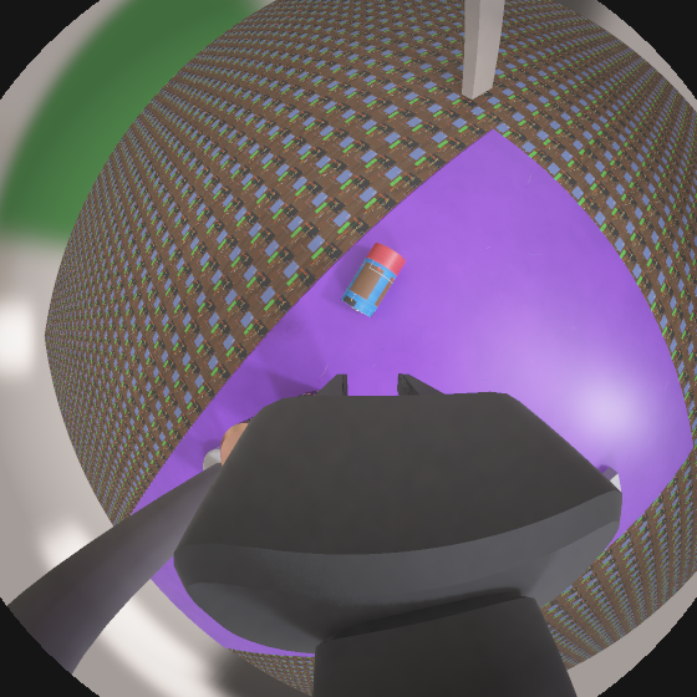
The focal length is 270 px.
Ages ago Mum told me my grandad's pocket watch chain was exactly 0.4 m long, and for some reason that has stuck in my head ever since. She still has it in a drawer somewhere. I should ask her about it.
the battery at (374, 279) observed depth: 0.221 m
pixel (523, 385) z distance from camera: 0.218 m
